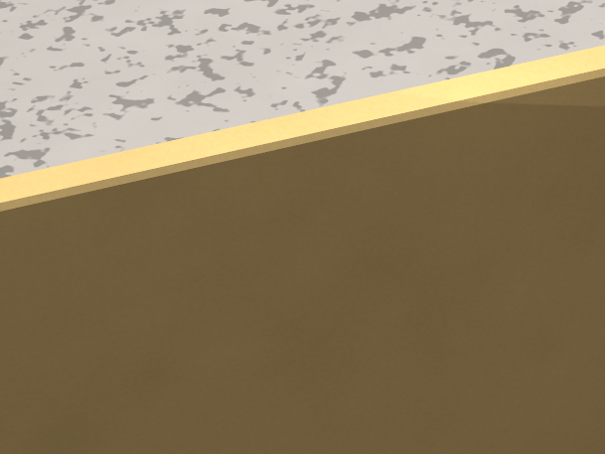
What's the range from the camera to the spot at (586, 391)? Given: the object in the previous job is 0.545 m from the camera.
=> That's 0.544 m.
